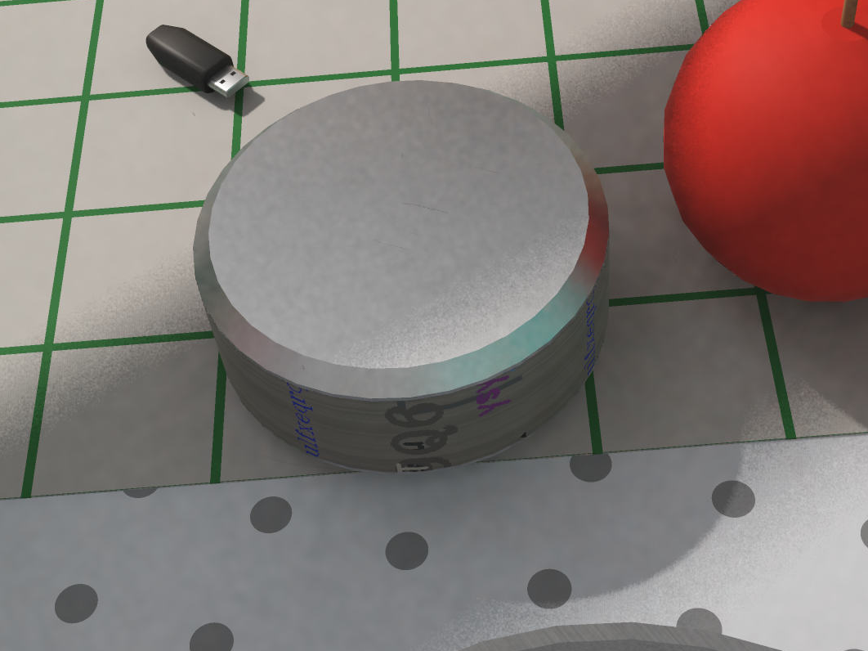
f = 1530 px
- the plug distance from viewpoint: 382 mm.
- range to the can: 299 mm.
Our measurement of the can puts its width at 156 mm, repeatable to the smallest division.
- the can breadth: 156 mm.
